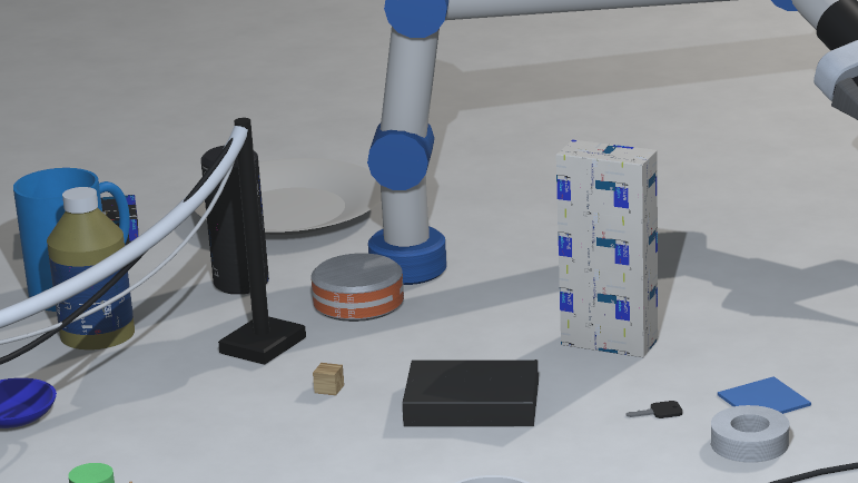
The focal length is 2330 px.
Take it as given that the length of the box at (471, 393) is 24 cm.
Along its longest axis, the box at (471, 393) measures 24 cm.
